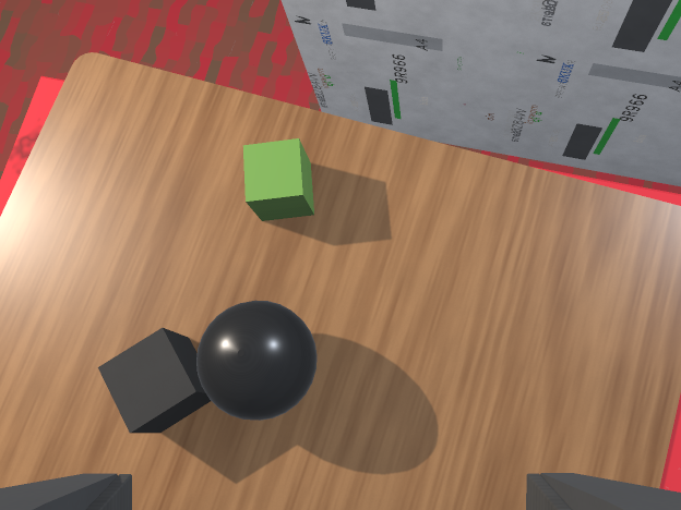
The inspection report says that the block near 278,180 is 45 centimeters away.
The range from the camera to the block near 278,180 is 45 centimeters.
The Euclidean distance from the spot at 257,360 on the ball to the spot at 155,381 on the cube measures 8 centimeters.
